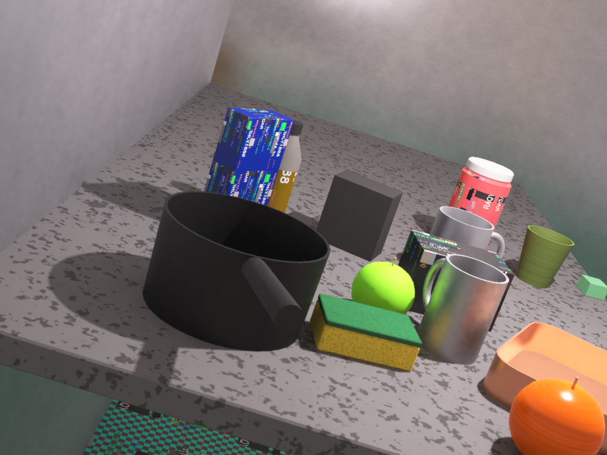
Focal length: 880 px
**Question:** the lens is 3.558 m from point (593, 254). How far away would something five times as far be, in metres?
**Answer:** 17.79

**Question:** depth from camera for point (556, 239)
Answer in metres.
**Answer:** 1.352

